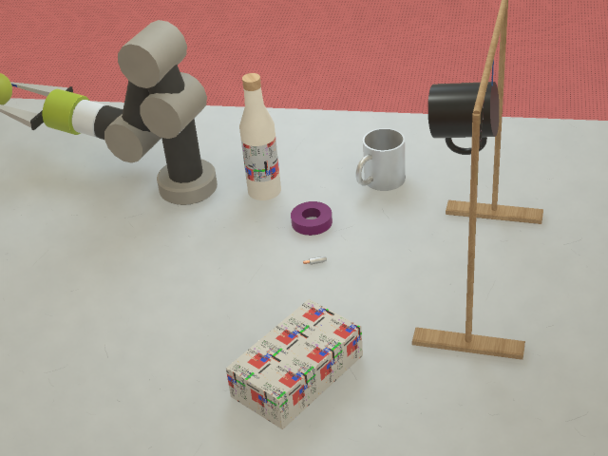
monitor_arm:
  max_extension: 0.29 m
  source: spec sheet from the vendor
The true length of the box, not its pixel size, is 0.19 m.
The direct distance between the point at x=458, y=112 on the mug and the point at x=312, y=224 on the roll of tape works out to 0.39 m.
